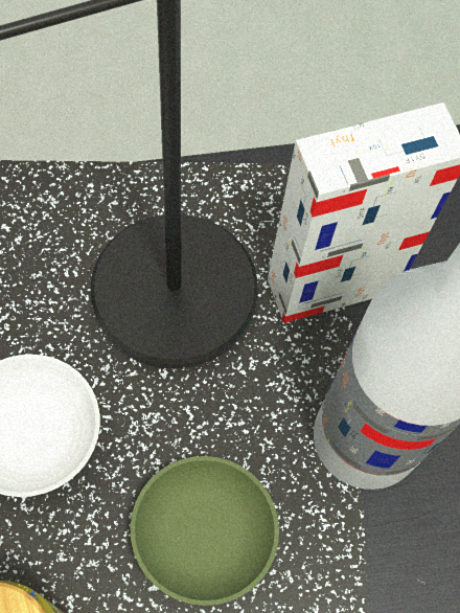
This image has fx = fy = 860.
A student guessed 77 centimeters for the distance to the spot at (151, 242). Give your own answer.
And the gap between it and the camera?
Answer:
65.6 centimeters or so.
